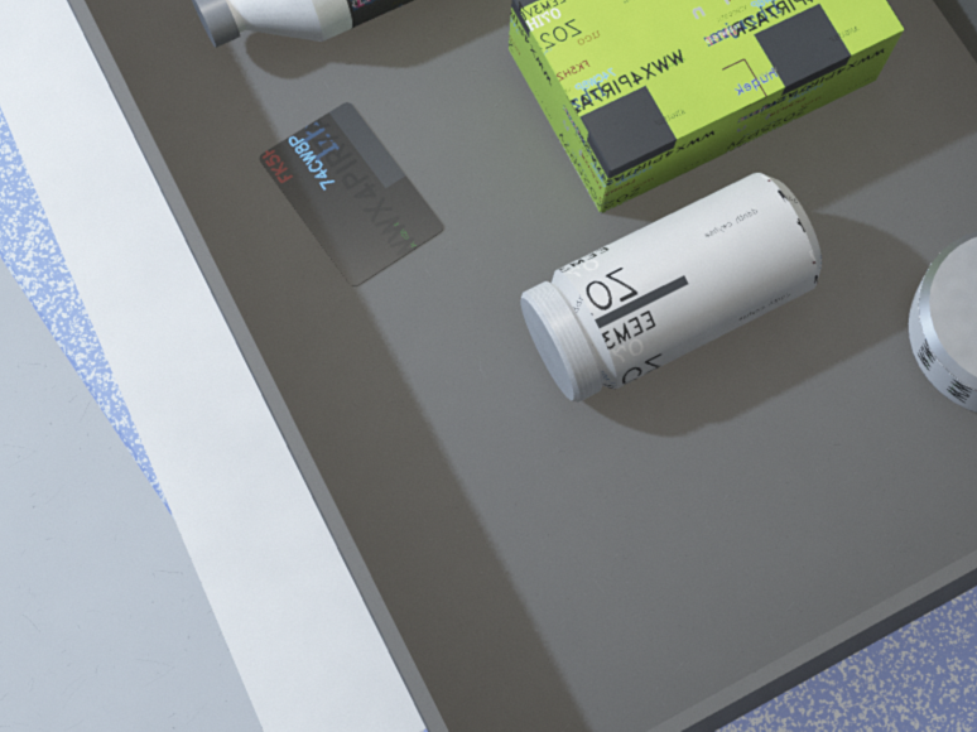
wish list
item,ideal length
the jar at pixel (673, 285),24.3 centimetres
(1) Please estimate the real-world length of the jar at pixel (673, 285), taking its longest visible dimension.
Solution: approx. 13.8 centimetres
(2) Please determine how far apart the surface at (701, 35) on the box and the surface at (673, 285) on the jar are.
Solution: approx. 12.5 centimetres
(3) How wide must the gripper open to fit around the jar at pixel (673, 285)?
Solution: approx. 5.9 centimetres
